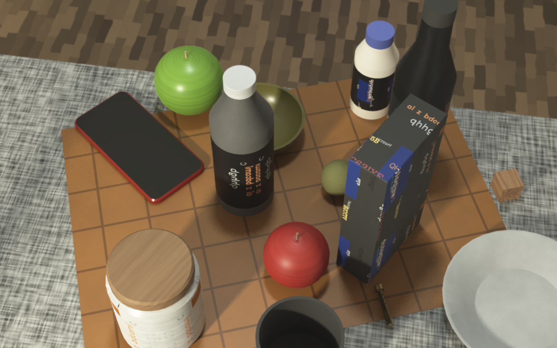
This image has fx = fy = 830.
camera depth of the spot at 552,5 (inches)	80.8
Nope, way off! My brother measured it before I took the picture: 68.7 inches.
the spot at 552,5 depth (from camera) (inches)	68.7
